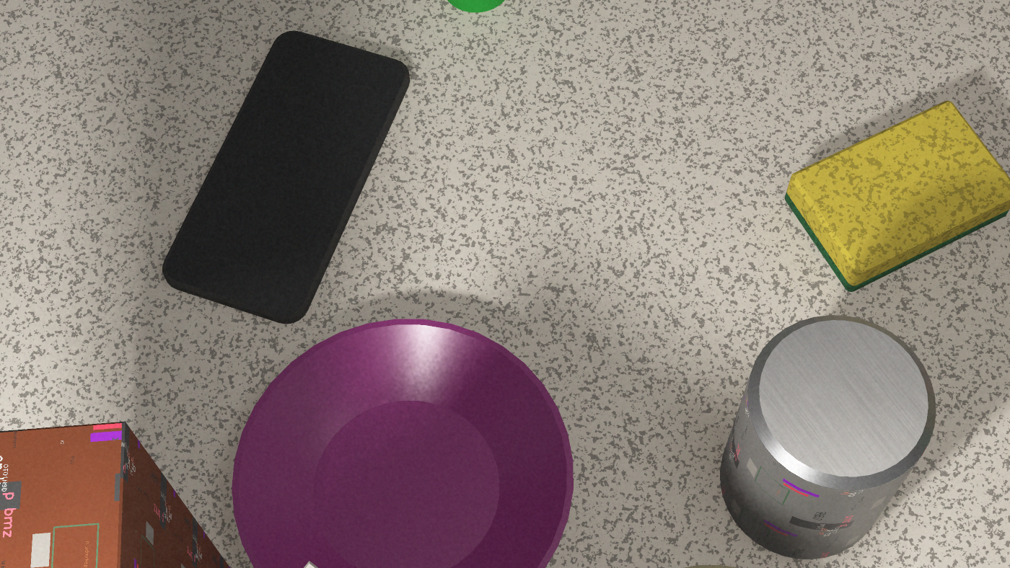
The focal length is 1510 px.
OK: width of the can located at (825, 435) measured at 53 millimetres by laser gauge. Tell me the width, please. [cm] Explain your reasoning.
True span = 5.3 cm (your figure)
There's nothing to calculate: the width is 5.3 cm.
